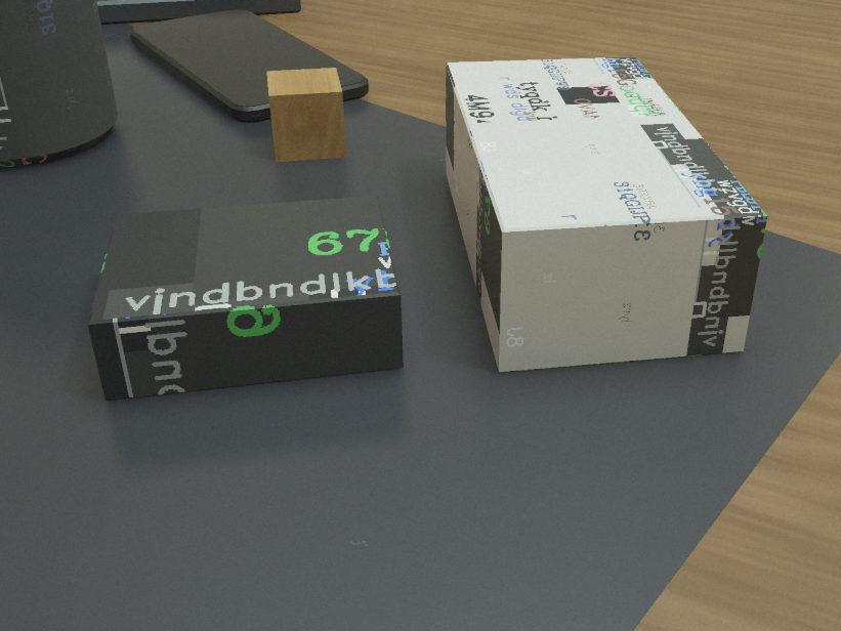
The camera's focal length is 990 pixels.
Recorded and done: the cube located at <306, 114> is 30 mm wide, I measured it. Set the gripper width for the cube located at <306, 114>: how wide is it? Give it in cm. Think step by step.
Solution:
Real span = 3.0 cm (given)
Answer: 3.0 cm
